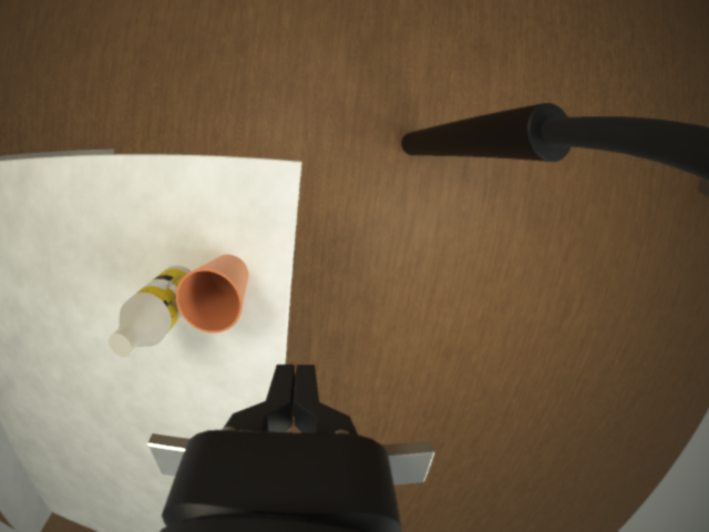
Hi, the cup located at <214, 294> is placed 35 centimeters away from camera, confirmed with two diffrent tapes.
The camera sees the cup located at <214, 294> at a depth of 35 centimeters.
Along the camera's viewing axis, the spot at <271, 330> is 38.8 centimeters out.
